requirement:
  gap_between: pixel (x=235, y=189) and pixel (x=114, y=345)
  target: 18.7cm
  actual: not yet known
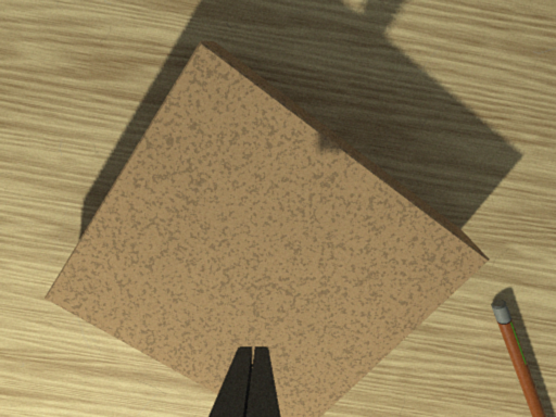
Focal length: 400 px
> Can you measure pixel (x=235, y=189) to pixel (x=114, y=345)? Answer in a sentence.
The Euclidean distance from pixel (x=235, y=189) to pixel (x=114, y=345) measures 13.6cm.
